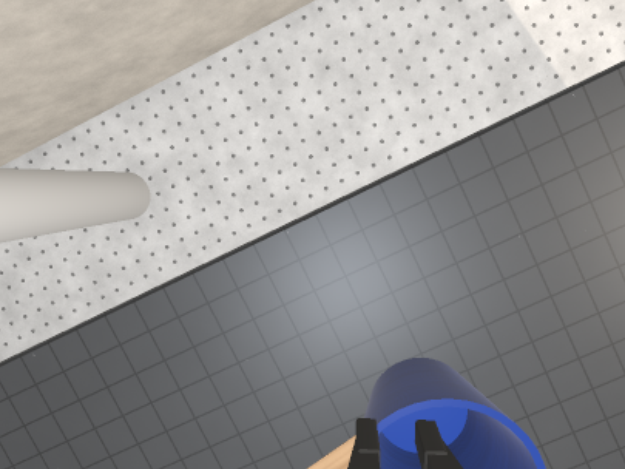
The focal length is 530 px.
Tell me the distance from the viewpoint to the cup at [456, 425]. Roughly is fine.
27 centimetres

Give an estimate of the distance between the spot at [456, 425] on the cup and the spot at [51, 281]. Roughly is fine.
97 centimetres

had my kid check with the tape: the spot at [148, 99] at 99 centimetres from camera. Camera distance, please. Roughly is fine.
99 centimetres

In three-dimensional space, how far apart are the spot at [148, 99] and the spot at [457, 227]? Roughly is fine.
86 centimetres

